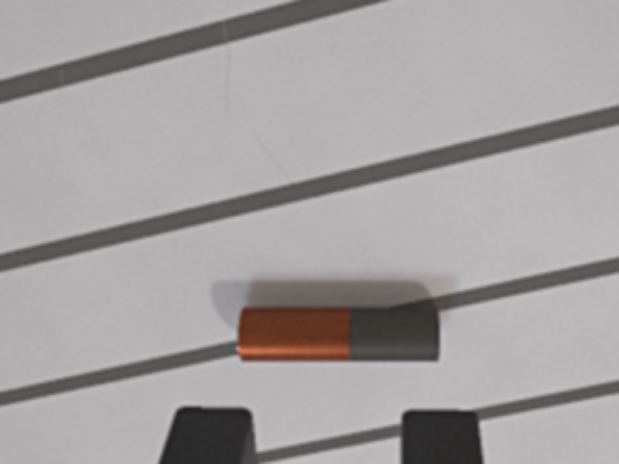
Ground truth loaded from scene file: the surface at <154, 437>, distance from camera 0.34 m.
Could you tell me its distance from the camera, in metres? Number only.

0.34

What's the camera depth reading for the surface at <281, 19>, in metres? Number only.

0.249

